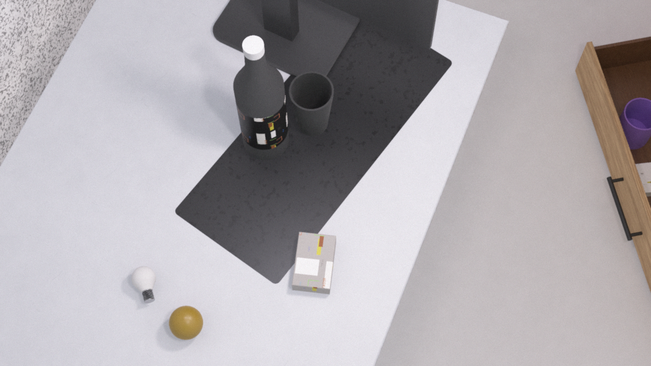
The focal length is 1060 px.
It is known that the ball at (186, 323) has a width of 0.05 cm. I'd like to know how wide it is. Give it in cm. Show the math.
0.05 cm can't be right, so I'll go by the picture.
Distance from the camera ≈ 157.9 cm
Edges: (174, 334), (197, 310)
Size in the image = √((197 - 174)² + (334 - 310)²) = 33 px
Actual size = distance from the camera × size in the image / focal length = 157.9 × 33 / 1060 = 4.9 cm
